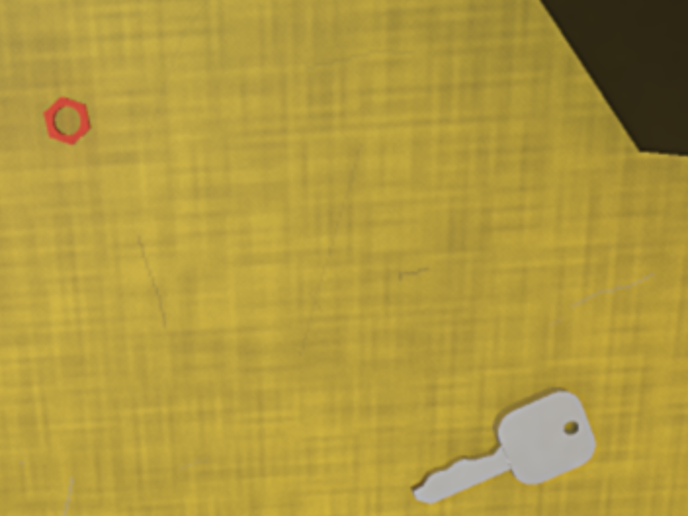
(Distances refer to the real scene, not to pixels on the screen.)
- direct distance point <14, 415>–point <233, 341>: 0.06 metres.
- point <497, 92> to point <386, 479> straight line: 0.101 metres.
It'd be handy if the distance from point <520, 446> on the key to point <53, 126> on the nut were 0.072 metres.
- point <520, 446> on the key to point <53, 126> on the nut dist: 0.143 metres.
